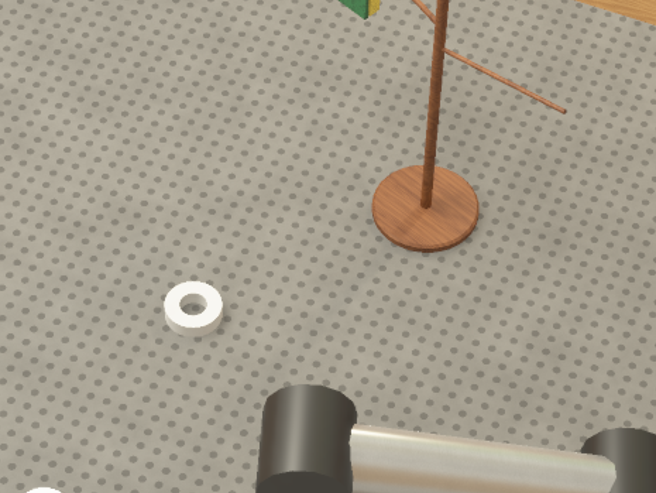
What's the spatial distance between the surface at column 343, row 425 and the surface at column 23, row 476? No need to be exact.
Approx. 2 feet.
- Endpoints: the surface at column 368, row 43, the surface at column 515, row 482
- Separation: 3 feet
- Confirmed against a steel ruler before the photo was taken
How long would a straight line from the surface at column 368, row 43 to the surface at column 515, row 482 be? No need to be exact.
3 feet.
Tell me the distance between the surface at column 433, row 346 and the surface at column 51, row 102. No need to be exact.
Approx. 2 feet.
